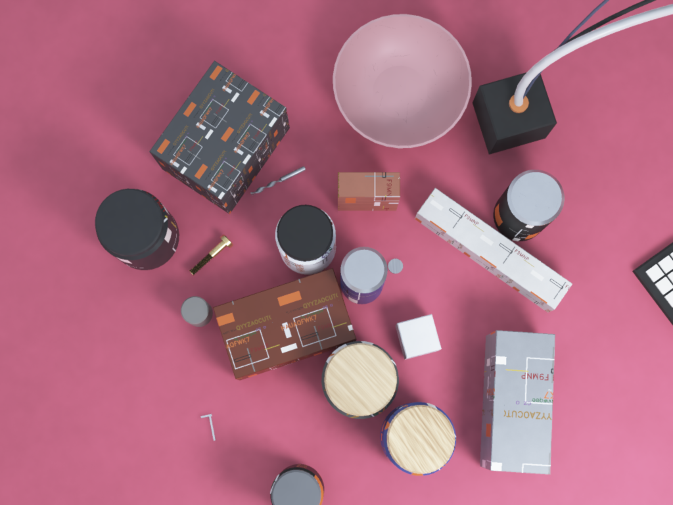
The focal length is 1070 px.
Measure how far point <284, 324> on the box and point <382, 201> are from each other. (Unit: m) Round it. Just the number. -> 0.19
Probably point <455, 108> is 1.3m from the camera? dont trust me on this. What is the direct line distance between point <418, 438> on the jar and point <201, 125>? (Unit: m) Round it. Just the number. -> 0.44
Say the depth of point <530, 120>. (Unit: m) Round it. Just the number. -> 1.29
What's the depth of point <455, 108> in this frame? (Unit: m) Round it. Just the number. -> 1.34
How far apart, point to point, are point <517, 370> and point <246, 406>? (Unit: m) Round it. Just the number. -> 0.33
